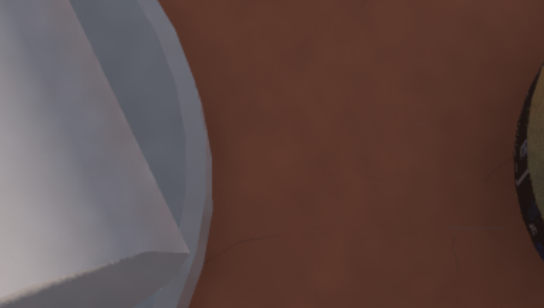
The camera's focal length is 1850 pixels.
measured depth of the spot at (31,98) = 26cm
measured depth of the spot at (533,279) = 42.1cm
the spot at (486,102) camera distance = 42.8cm
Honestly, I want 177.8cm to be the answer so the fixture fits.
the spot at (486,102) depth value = 42.8cm
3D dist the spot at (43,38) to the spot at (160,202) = 3.3cm
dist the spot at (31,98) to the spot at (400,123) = 17.9cm
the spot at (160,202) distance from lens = 28.4cm
